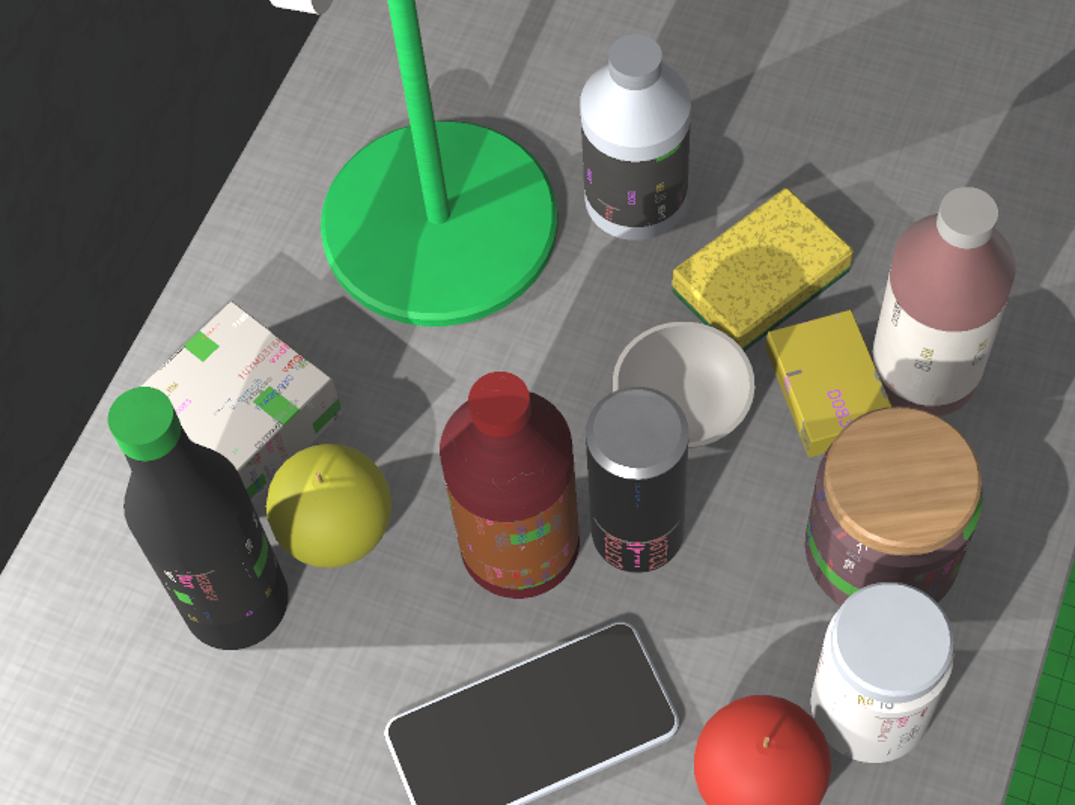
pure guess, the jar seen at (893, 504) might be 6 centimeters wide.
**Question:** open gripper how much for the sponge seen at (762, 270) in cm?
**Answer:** I'd estimate 7 centimeters.

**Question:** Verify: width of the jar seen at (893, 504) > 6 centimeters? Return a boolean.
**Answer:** True

